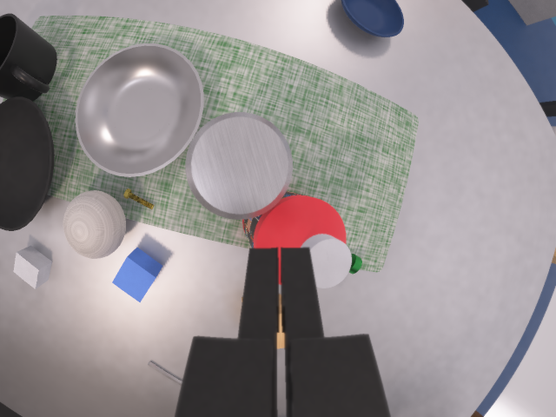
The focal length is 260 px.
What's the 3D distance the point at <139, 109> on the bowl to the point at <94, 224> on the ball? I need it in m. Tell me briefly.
About 0.13 m apart.
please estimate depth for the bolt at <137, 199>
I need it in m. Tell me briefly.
0.24 m from the camera.
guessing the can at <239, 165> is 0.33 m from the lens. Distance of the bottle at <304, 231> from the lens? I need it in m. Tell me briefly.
0.16 m from the camera.
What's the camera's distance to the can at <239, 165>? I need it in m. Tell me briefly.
Depth: 0.15 m.
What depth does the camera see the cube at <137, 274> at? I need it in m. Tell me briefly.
0.22 m or so.
